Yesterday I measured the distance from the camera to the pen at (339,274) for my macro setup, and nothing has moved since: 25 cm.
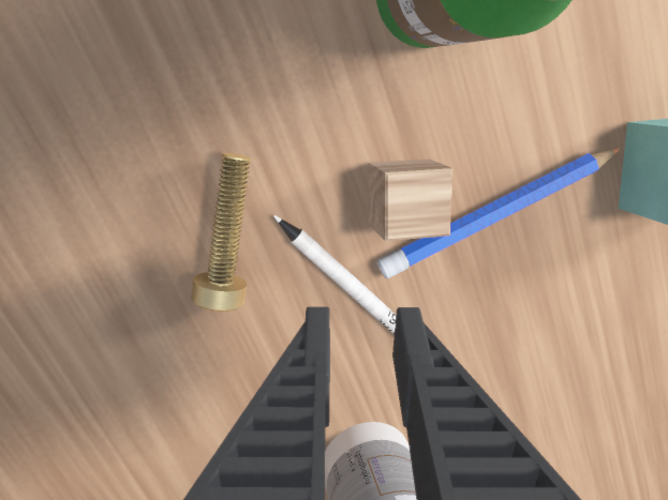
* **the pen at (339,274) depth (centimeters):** 25
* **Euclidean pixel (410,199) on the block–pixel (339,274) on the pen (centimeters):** 5
